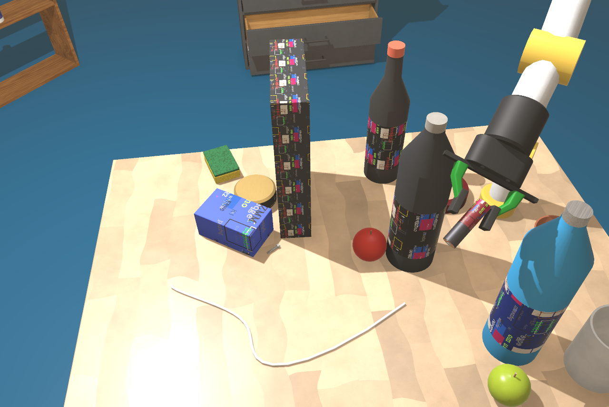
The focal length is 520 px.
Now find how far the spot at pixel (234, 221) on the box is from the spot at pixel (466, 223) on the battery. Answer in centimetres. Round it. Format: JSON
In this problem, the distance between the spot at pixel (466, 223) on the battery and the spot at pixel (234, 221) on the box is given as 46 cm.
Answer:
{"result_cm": 46}
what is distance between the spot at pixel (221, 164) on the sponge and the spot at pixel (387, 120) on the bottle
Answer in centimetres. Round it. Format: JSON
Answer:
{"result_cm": 36}
